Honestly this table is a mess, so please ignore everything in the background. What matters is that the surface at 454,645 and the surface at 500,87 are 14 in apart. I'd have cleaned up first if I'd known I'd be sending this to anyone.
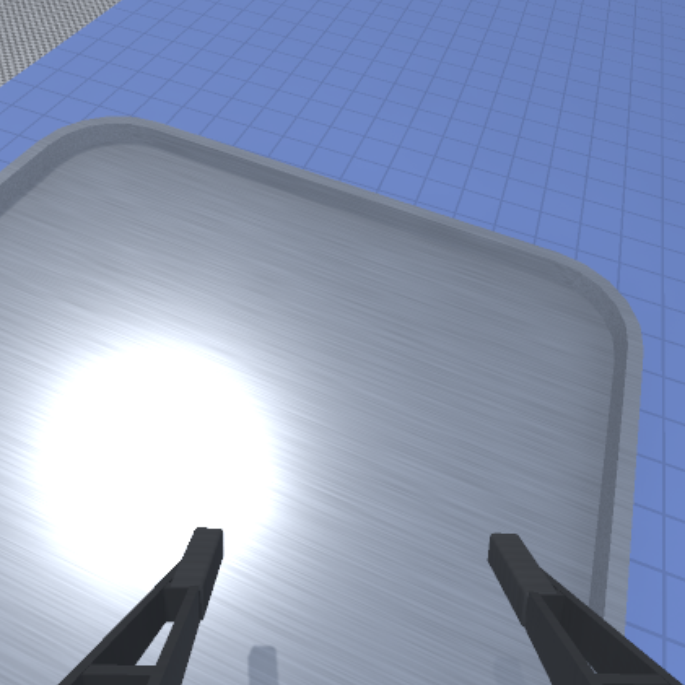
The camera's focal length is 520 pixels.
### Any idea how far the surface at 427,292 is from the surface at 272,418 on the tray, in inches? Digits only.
3.9

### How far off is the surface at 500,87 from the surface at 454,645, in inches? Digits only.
14

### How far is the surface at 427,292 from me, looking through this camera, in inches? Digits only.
9.9

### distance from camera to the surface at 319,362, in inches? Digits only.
8.7

